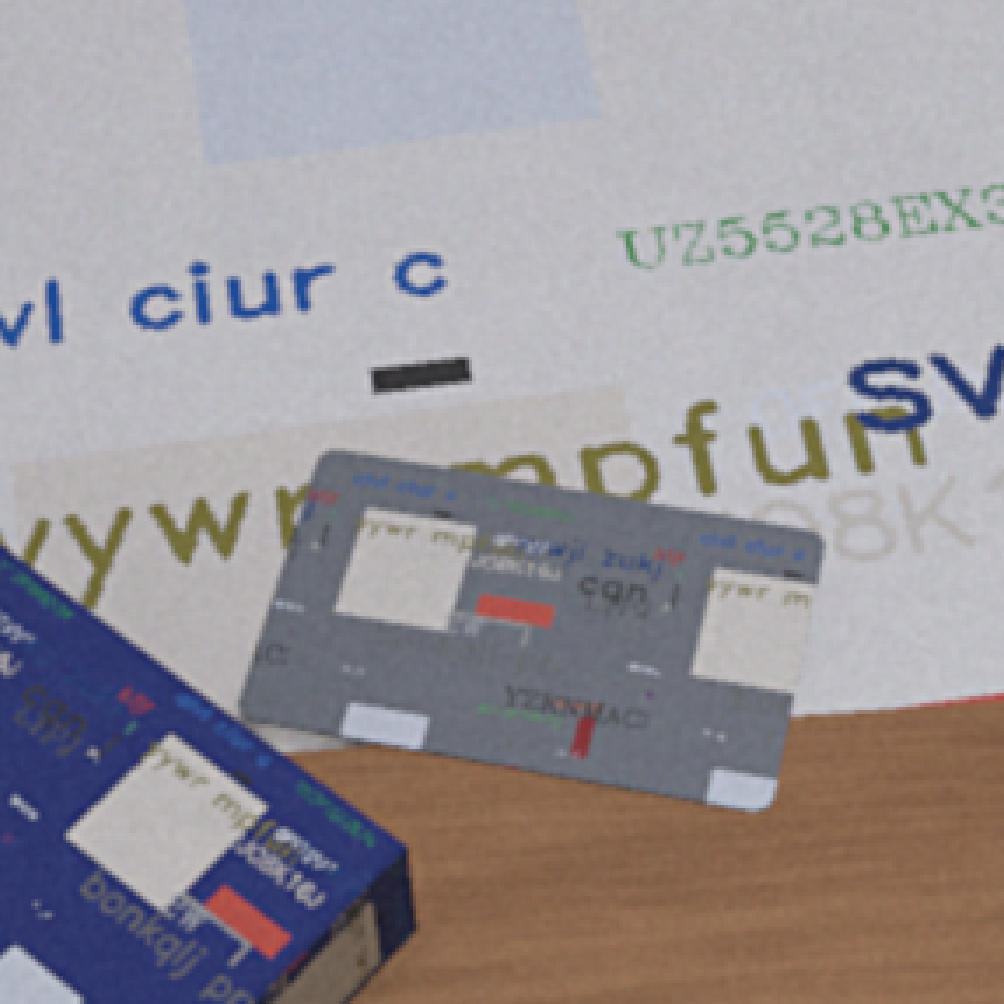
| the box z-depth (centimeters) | 42 |
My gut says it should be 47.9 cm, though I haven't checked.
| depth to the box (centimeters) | 42 |
